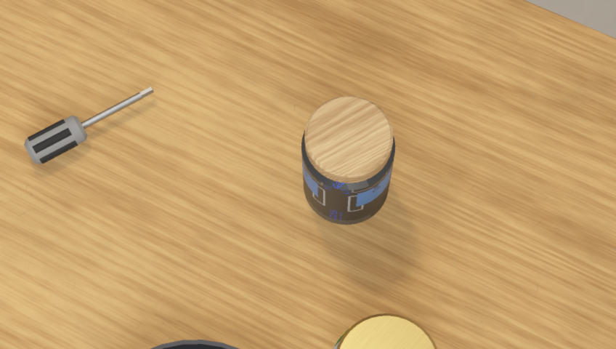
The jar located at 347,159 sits 67 centimetres from the camera.
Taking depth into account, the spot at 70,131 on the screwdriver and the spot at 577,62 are 40 centimetres apart.
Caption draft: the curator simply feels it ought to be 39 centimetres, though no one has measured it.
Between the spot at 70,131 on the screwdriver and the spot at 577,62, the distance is 40 centimetres.
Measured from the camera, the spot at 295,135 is 78 centimetres away.
